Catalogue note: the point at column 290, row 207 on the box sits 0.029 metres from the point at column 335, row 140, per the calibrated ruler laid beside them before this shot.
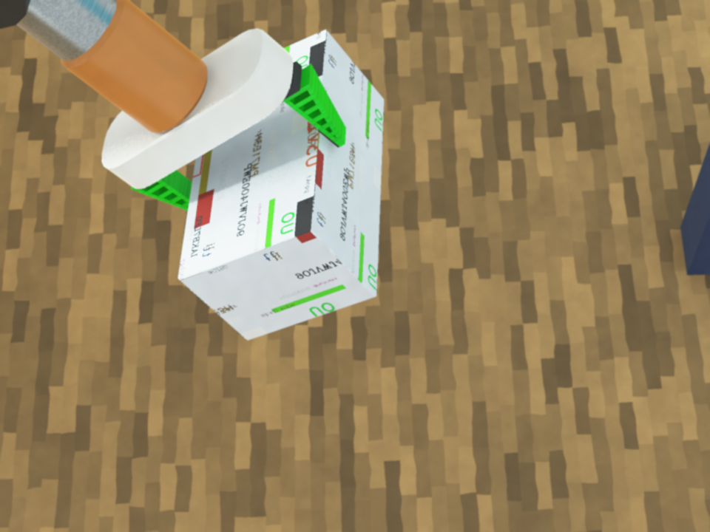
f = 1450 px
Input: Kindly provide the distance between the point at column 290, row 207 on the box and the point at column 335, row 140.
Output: 0.029 metres
